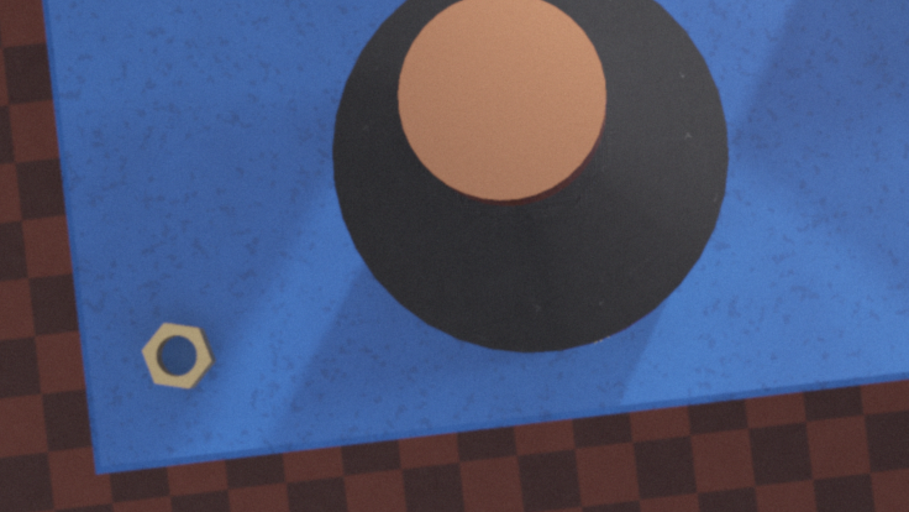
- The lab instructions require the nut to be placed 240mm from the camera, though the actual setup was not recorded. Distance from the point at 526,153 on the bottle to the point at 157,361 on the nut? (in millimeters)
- 314mm
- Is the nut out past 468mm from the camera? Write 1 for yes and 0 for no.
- 1
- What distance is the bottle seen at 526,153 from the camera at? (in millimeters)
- 353mm
